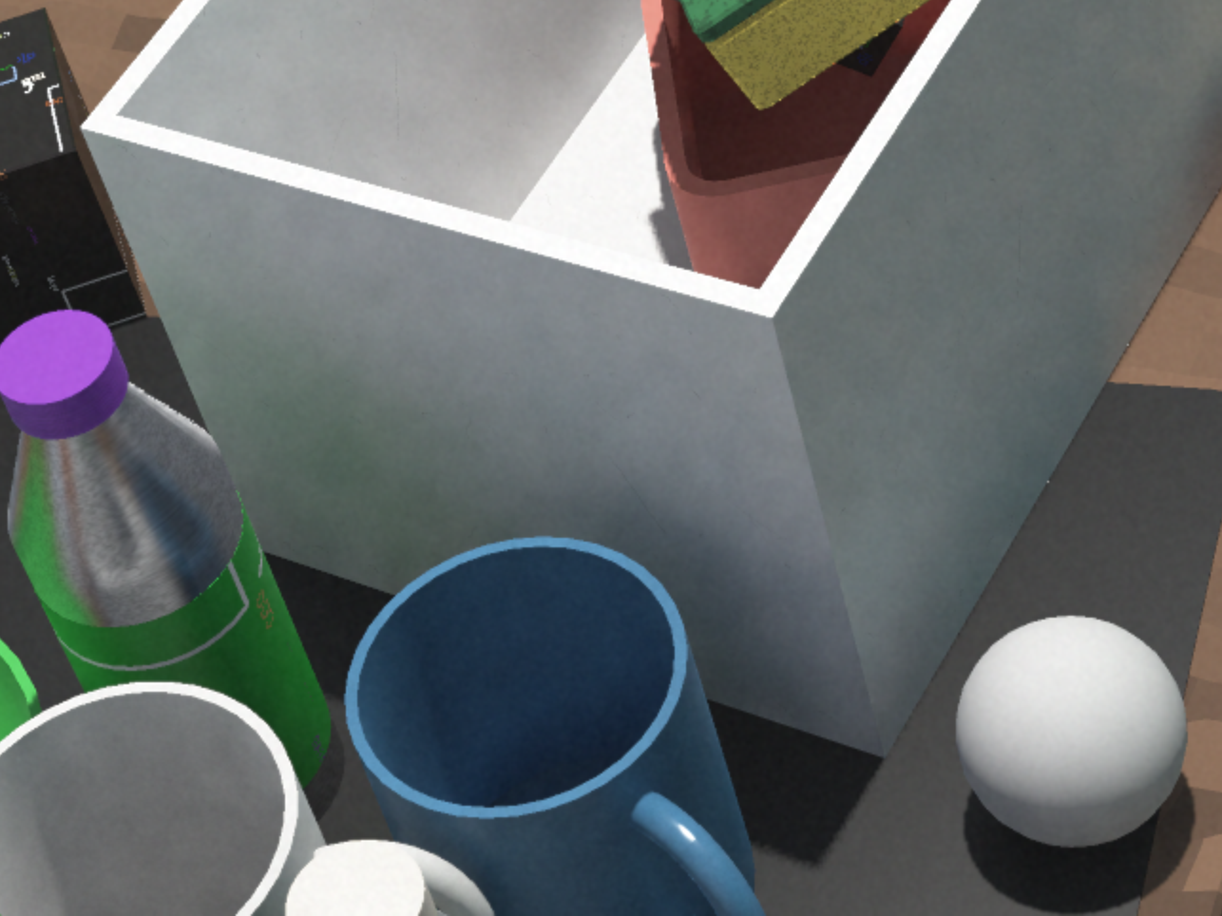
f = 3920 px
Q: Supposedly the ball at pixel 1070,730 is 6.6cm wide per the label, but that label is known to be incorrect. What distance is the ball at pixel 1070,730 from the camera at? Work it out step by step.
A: True span ≈ 5.6 cm
Edge pixels: (956, 731), (1186, 731)
Span in pixels = 1186 - 956 = 230 px
Depth = focal length · true span / span in pixels = 3920 · 5.6 / 230 = 95.4 cm
